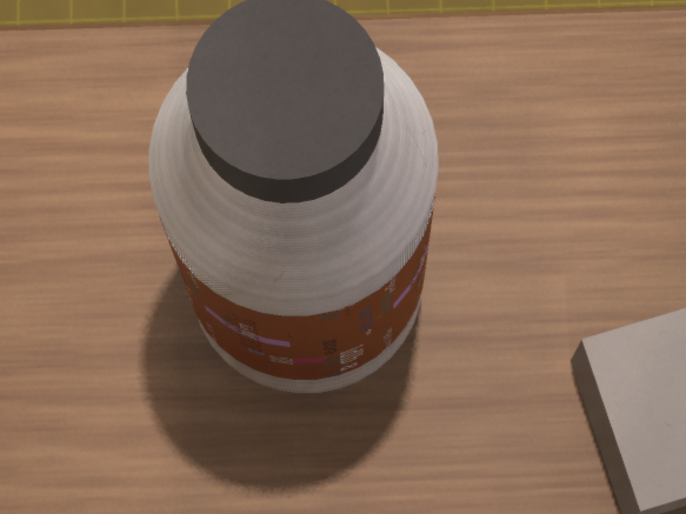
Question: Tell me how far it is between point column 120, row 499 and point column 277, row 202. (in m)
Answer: 0.119 metres

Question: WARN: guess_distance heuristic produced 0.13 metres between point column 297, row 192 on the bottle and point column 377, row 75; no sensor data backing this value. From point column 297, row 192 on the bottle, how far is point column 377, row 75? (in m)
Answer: 0.022 metres

